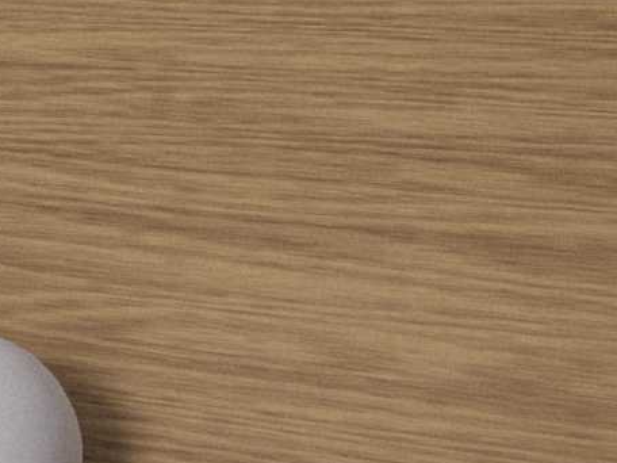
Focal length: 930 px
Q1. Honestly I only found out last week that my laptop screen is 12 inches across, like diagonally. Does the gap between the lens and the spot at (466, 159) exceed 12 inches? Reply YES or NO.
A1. NO.

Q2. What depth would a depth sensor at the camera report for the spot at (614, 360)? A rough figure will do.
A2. 7 inches.

